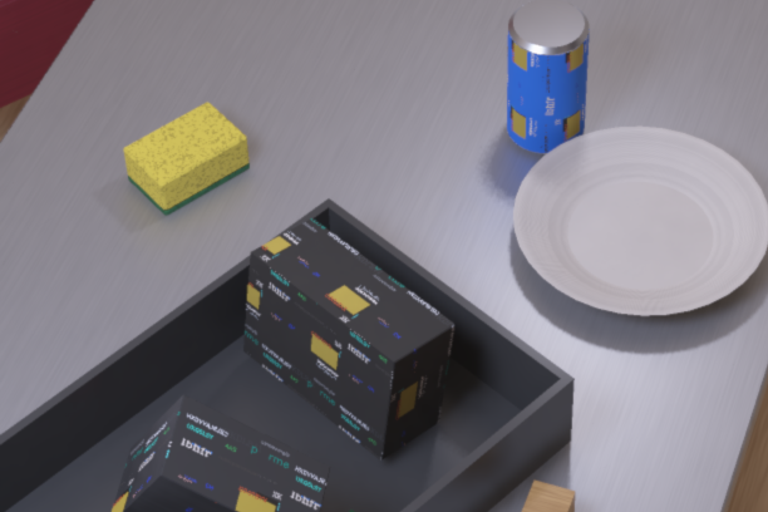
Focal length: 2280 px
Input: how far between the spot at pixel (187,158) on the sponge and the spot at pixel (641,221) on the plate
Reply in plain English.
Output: The Euclidean distance from the spot at pixel (187,158) on the sponge to the spot at pixel (641,221) on the plate measures 0.37 meters.
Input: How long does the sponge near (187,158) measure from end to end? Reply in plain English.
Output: Along its longest axis, the sponge near (187,158) measures 0.09 meters.
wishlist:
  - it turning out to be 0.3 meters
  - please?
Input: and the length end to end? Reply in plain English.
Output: The true length of the sponge near (187,158), not its pixel size, is 0.09 meters.
